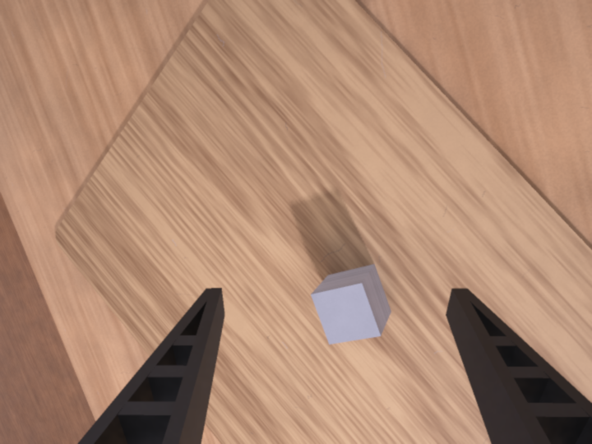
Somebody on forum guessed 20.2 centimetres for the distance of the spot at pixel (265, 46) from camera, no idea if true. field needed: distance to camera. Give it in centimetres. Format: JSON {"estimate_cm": 19.5}
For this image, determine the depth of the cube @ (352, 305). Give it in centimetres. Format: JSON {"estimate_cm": 18.2}
